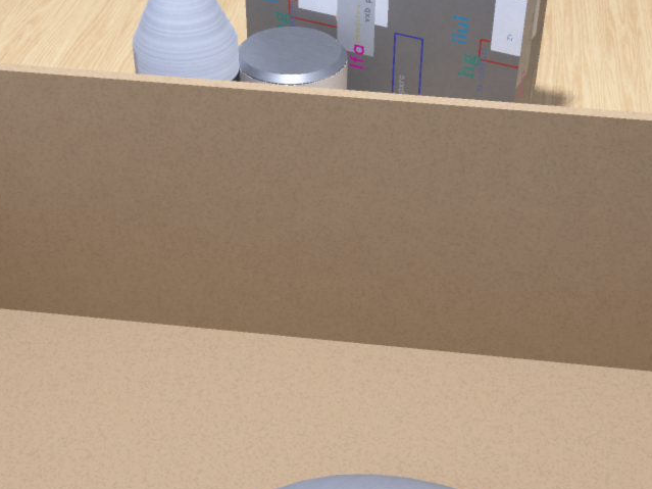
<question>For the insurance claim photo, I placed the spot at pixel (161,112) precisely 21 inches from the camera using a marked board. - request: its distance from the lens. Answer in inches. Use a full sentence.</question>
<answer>Along the camera's viewing axis, the spot at pixel (161,112) is 21 inches out.</answer>
